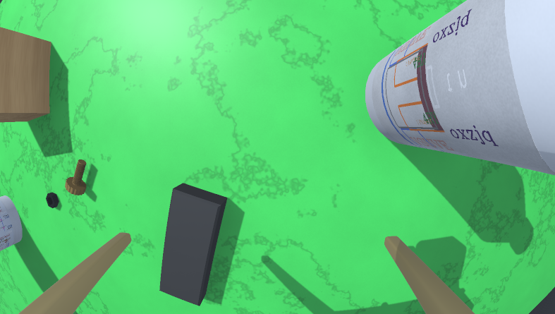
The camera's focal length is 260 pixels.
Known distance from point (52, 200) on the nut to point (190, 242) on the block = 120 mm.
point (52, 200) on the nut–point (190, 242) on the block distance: 120 mm.
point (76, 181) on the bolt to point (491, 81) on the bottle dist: 194 mm.
